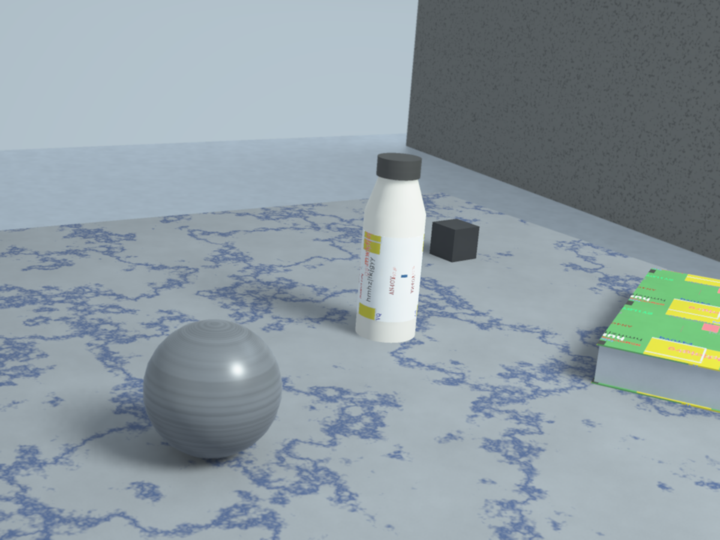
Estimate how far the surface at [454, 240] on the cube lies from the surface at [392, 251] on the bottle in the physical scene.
22 centimeters
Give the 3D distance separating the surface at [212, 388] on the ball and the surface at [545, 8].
426 centimeters
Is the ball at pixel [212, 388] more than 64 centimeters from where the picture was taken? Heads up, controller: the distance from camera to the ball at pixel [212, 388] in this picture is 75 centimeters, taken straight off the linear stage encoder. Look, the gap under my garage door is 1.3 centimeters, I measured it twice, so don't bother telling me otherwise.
yes
